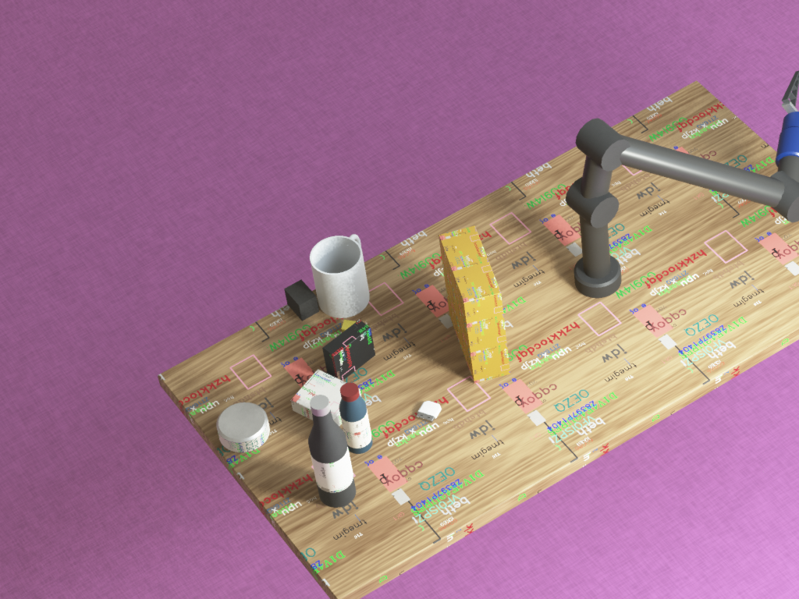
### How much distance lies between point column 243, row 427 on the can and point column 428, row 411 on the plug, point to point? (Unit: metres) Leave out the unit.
0.31

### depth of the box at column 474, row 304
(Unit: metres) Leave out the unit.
4.29

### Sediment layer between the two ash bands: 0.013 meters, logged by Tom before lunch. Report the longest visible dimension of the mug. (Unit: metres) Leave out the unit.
0.14

